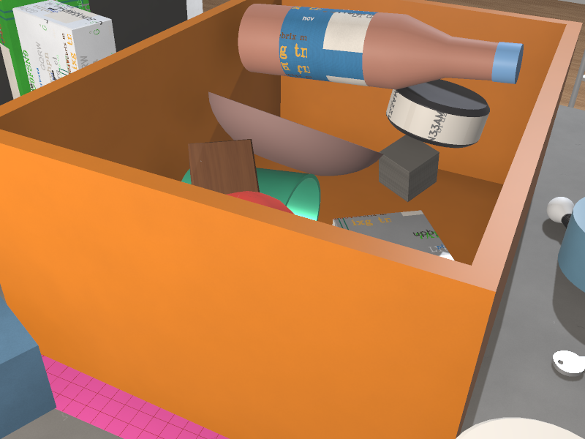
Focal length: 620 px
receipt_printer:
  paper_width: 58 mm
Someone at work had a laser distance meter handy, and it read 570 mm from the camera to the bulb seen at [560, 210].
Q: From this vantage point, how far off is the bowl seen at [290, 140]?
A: 440 mm
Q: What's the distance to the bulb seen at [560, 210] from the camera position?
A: 570 mm
